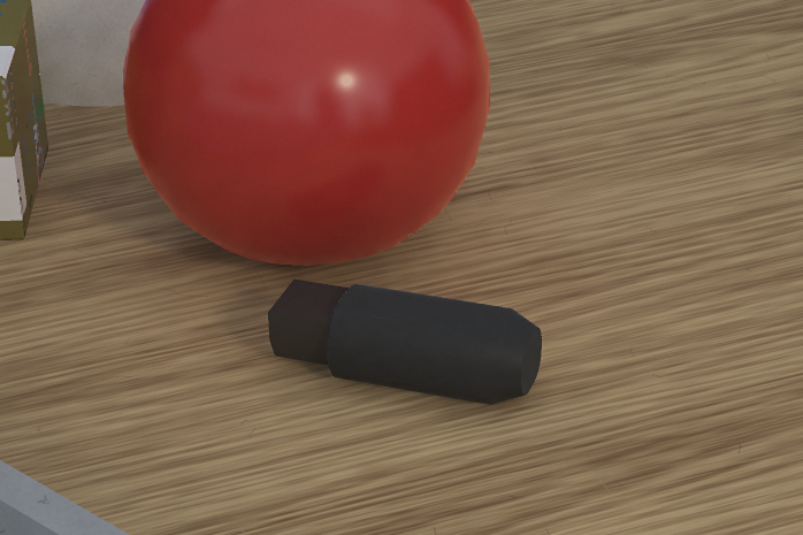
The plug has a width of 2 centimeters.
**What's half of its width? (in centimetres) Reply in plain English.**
Going by the figure you gave, it's 1 centimeter.

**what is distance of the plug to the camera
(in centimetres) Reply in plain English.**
The range from the camera to the plug is 44 centimeters.

